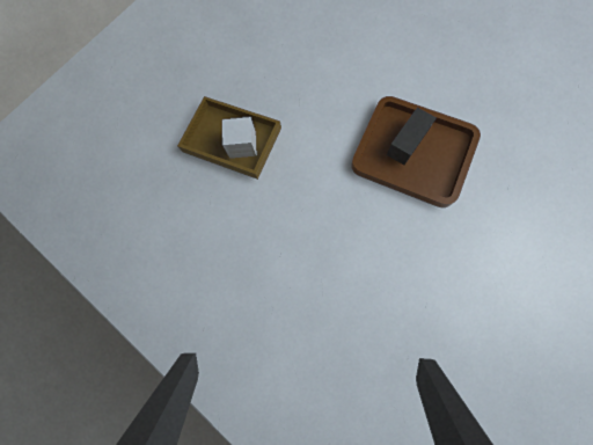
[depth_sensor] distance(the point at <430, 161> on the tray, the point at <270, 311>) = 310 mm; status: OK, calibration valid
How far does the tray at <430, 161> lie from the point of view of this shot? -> 474 mm
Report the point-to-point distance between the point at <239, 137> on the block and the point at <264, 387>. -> 332 mm
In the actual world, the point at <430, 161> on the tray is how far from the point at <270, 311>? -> 310 mm
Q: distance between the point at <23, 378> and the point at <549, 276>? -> 2128 mm
